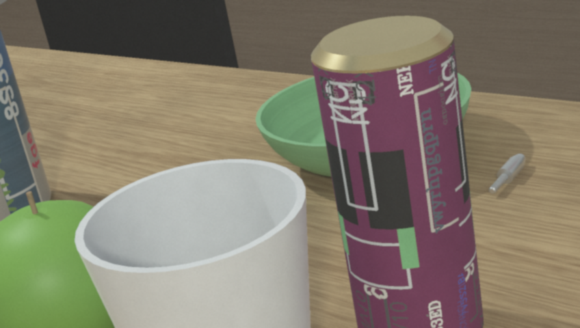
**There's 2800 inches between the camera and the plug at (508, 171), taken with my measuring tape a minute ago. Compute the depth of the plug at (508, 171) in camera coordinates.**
About 19.8 inches, going by the photo. Is 2800 inches a typo?

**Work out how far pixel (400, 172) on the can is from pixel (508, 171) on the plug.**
7.3 inches

